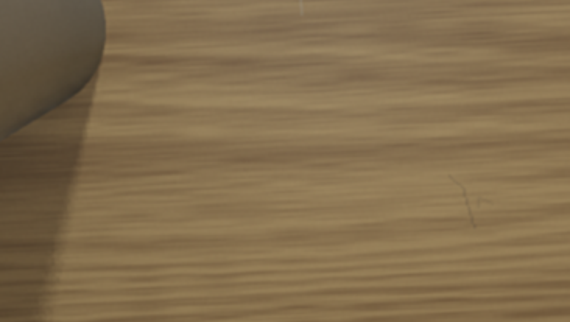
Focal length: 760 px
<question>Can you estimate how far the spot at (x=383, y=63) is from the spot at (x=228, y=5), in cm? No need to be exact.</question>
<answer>5 centimetres</answer>
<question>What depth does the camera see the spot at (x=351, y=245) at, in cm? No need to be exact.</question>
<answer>25 centimetres</answer>
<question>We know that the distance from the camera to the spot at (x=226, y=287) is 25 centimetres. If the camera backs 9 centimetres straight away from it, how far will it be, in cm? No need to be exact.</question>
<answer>34 centimetres</answer>
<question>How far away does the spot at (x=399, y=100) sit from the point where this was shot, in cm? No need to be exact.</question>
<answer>23 centimetres</answer>
